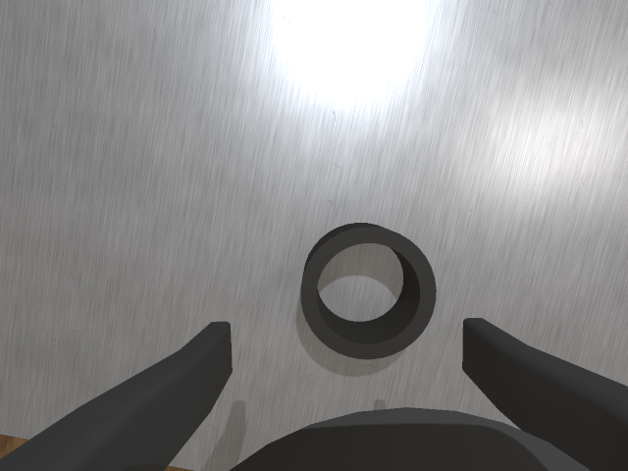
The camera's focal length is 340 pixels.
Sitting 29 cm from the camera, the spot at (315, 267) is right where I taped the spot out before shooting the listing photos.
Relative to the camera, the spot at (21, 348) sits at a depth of 35.7 cm.
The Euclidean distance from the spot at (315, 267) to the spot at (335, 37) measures 21.9 cm.
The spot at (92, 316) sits 35.3 cm from the camera.
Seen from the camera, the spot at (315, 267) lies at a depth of 29 cm.
